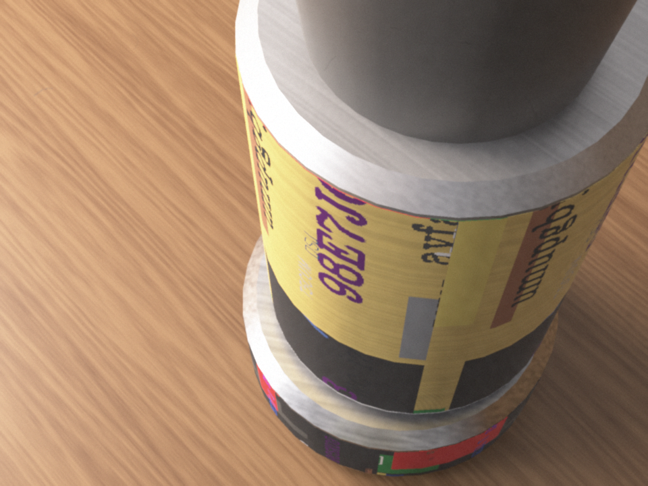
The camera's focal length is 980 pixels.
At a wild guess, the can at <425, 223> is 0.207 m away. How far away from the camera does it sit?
I'd say 0.153 m.
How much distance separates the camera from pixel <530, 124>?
0.151 m, roughly.
